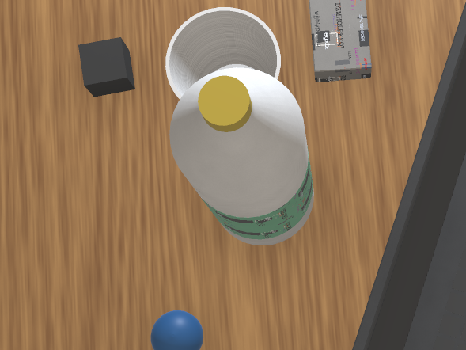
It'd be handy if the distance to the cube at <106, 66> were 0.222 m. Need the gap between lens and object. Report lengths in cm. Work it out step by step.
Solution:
True size ≈ 4.2 cm
Edges: (82, 71), (130, 62)
Size in the image = √((130 − 82)² + (71 − 62)²) = 49 px
Focal length ≈ 1050 px
Distance from the camera = focal length × true size / size in the image = 1050 × 4.2 / 49 = 90.0 cm
